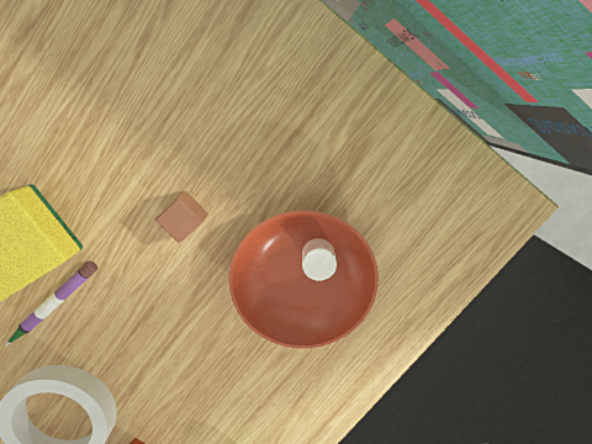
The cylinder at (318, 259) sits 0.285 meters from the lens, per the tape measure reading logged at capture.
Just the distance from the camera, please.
The depth of the cylinder at (318, 259) is 0.285 meters.

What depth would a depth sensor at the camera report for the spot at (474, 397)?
The spot at (474, 397) is at a depth of 0.611 meters.

